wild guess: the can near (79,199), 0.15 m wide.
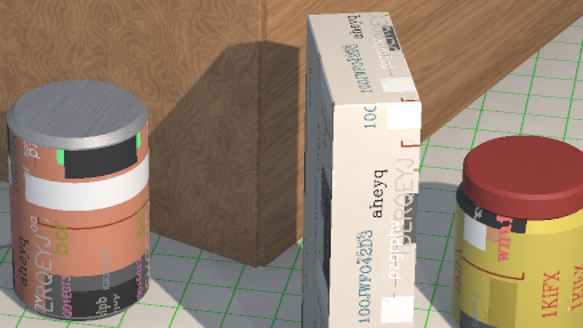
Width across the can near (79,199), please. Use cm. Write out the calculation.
Distance from the camera ~ 135.3 cm
Edges: (10, 202), (148, 199)
Size in pixels = sqrt((148 - 10)**2 + (202 - 199)**2) = 138 px
Focal length ~ 2570 px
Actual size = distance from the camera * size in pixels / focal length = 135.3 * 138 / 2570 = 7.3 cm
